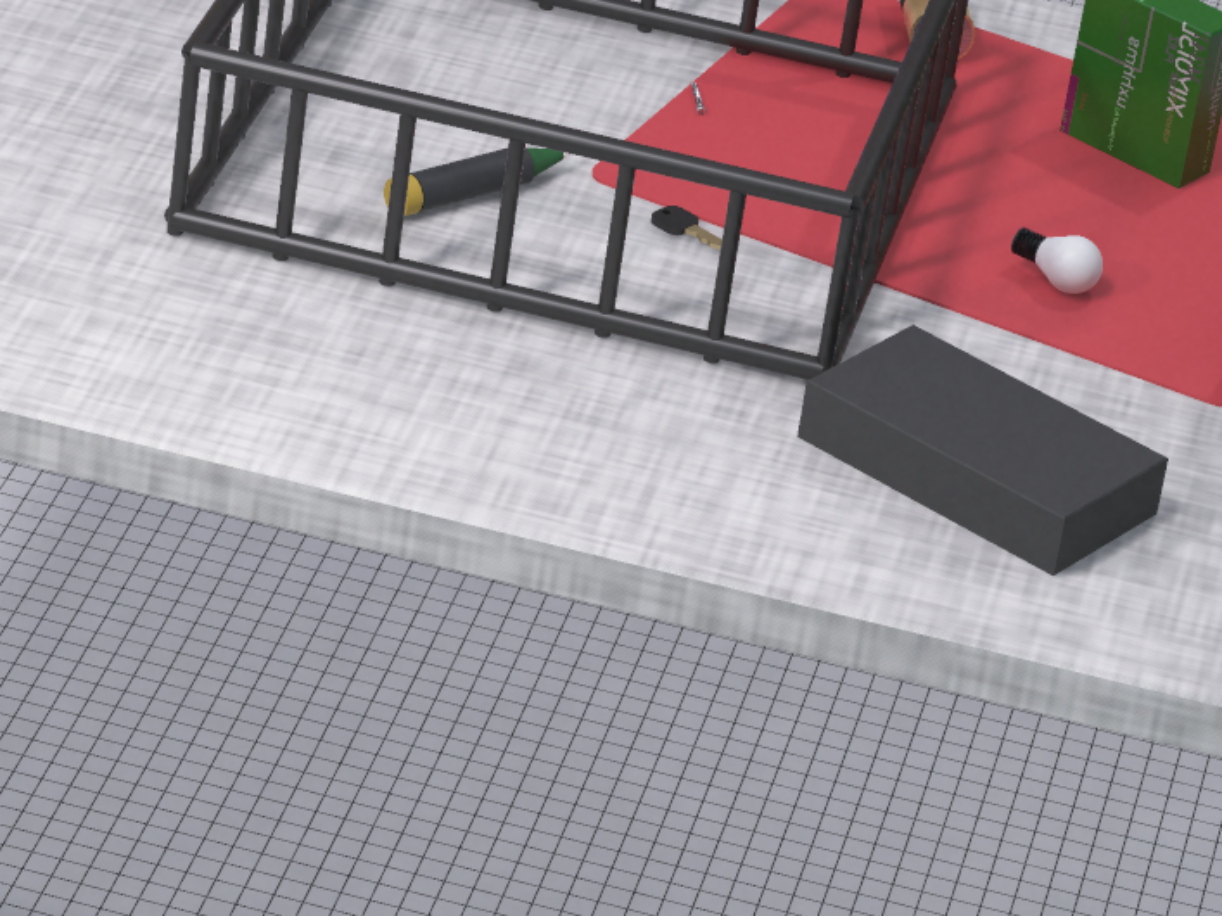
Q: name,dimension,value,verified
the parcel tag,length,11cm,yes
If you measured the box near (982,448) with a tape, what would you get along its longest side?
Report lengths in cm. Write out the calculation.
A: Depth ~ 251.2 cm
Edge pixels: (831, 368), (1132, 528)
Size in pixels = sqrt((1132 - 831)**2 + (528 - 368)**2) = 341 px
Focal length ~ 5710 px
Physical size = depth * size in pixels / focal length = 251.2 * 341 / 5710 = 15.0 cm
